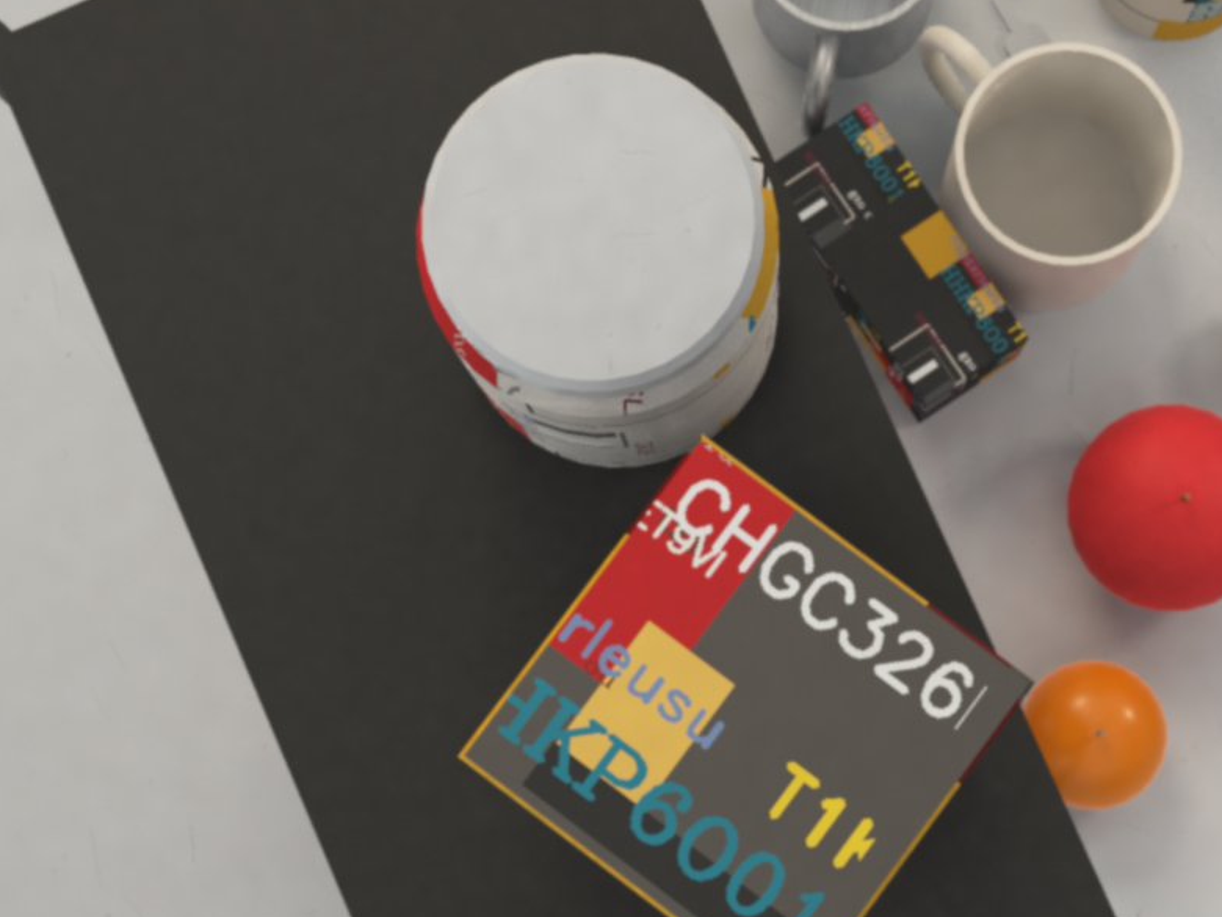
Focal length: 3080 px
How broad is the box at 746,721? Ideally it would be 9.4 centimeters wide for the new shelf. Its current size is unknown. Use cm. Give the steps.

Depth ≈ 53.6 cm
Endpoints: (580, 596), (914, 847)
Span in the image = √((914 - 580)² + (847 - 596)²) = 418 px
Actual span = depth · span in the image / focal length = 53.6 · 418 / 3080 = 7.3 cm
